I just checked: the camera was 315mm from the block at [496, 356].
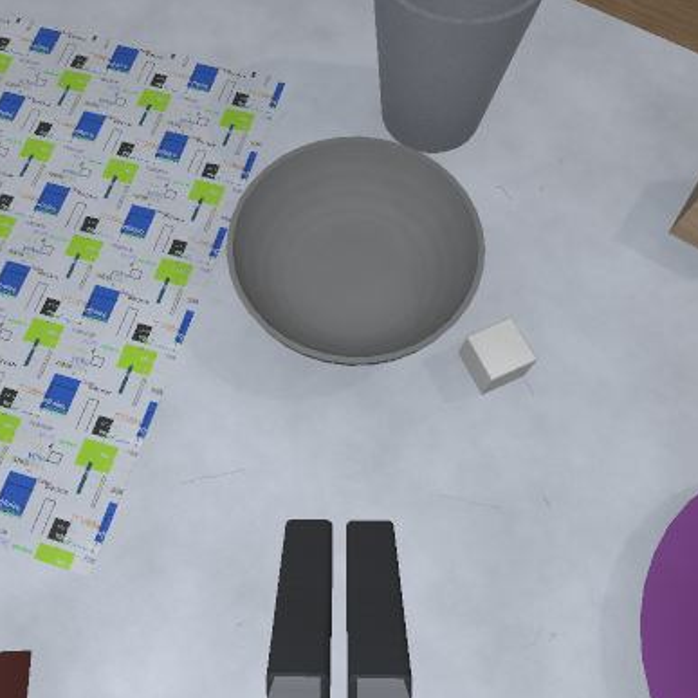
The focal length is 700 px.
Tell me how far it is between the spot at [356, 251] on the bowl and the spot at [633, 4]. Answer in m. 1.107
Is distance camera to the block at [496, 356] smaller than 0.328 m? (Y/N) Y
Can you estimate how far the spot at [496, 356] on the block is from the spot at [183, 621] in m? 0.178
